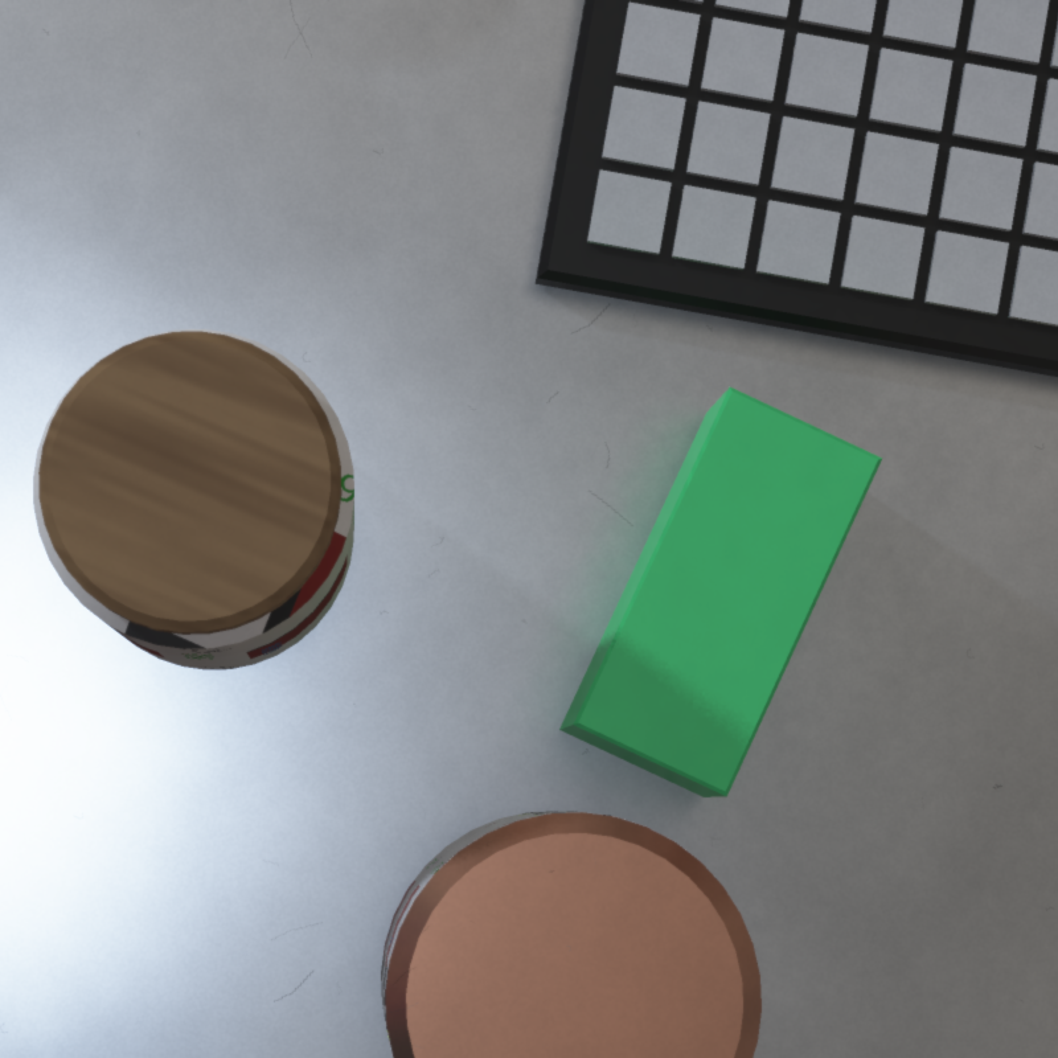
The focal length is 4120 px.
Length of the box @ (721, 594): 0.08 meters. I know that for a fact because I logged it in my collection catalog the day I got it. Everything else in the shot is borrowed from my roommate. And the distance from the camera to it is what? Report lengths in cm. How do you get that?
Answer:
Real size = 8.0 cm, as given
Edges: (640, 768), (801, 421)
Apparent size = sqrt((801 - 640)^2 + (768 - 421)^2) = 383 px
Depth = focal length * real size / apparent size = 4120 * 8.0 / 383 = 86.1 cm
